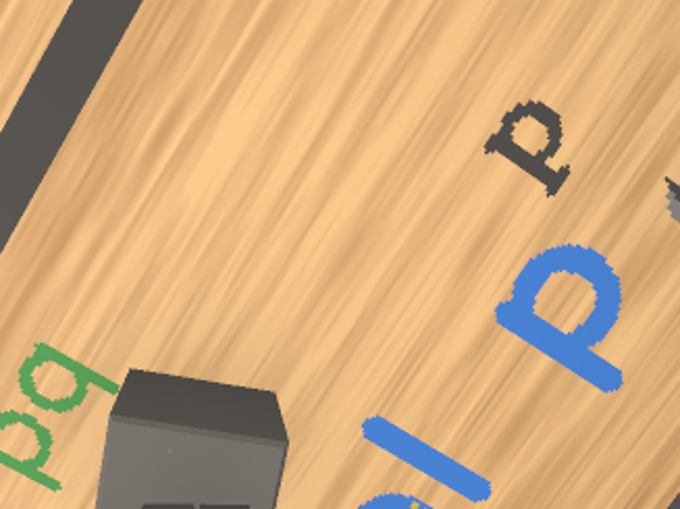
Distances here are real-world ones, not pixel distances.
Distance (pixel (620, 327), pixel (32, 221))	104 mm.
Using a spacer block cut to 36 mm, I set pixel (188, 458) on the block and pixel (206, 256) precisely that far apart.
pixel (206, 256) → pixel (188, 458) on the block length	36 mm.
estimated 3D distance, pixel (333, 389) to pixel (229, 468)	32 mm.
